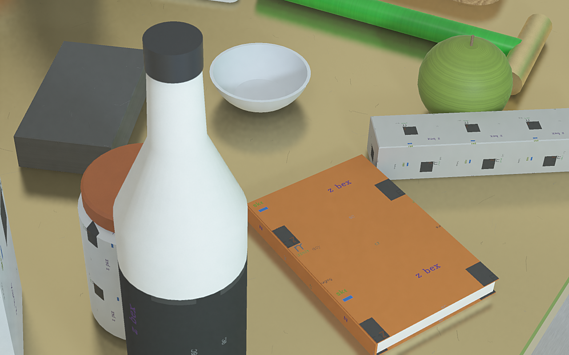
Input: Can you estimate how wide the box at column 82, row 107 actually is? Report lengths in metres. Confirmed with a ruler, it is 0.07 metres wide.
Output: 0.07 meters
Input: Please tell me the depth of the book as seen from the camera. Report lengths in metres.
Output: 0.616 meters
